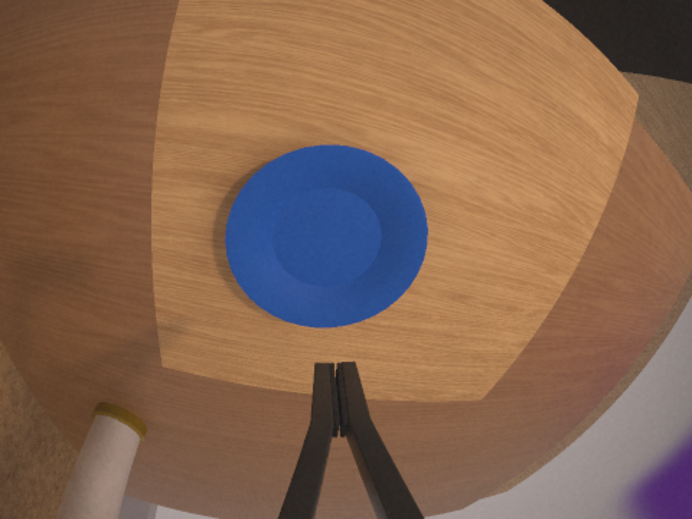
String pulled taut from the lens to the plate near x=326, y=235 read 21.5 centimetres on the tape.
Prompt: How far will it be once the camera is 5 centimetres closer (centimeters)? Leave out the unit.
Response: 16.5

